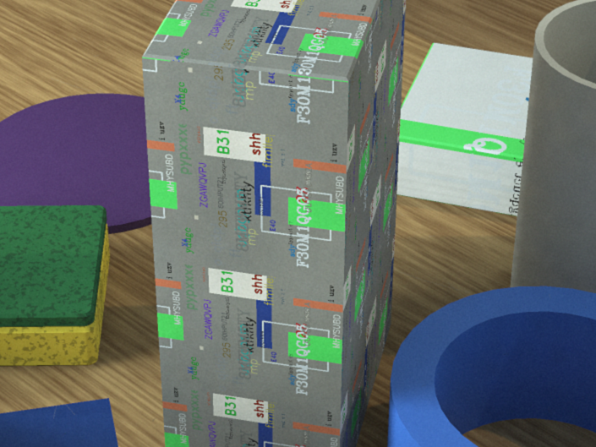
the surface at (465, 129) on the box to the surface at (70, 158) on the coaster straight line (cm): 16.8
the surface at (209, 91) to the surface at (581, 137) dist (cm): 16
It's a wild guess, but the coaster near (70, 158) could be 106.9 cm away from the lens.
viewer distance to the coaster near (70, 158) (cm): 70.8
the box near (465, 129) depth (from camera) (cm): 68
